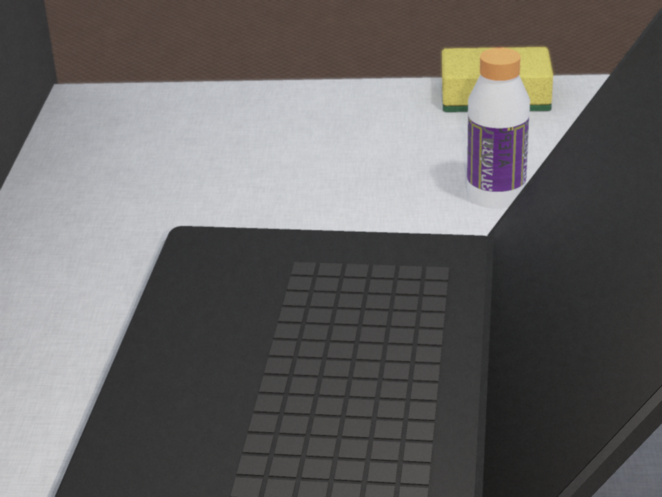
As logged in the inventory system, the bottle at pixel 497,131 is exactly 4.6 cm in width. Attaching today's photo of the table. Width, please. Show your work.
Actual size = 4.6 cm (given)
There's nothing to calculate: the width is 4.6 cm.
